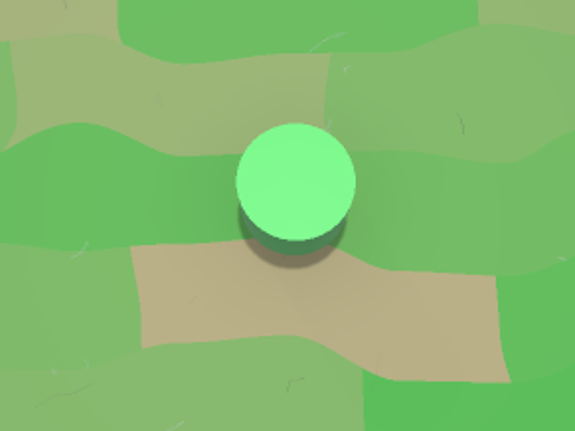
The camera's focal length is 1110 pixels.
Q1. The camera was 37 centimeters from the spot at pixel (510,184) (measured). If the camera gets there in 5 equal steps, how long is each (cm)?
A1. 7.4 centimeters.

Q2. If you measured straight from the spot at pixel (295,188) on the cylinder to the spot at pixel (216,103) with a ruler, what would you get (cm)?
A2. About 5.9 centimeters.

